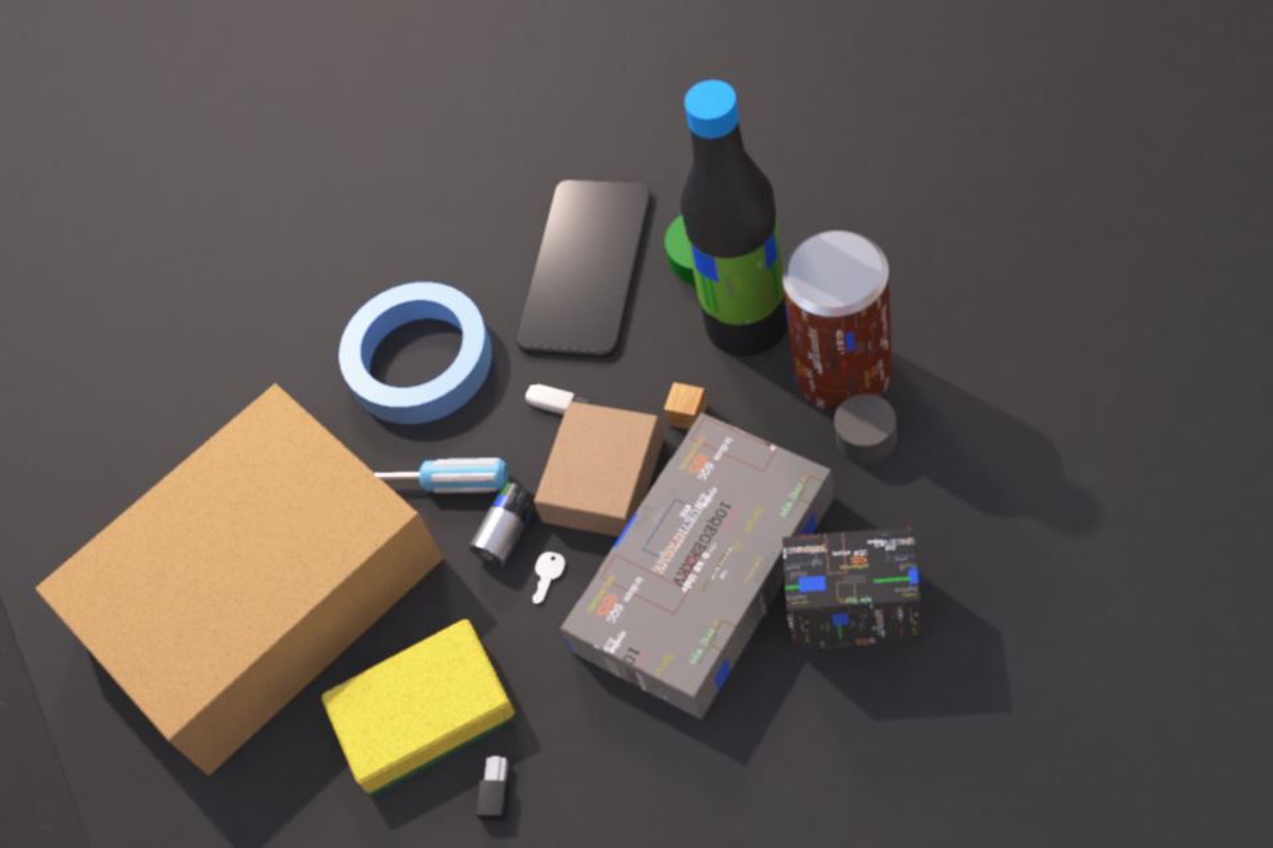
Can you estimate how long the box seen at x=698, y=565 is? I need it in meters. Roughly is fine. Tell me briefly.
0.18 metres or so.
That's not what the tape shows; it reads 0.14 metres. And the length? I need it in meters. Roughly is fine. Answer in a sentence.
It's 0.14 metres long.
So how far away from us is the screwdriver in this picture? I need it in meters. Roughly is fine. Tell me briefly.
0.86 metres from the camera.
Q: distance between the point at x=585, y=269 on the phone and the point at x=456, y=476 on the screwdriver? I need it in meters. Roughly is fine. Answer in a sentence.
I get 0.15 metres.
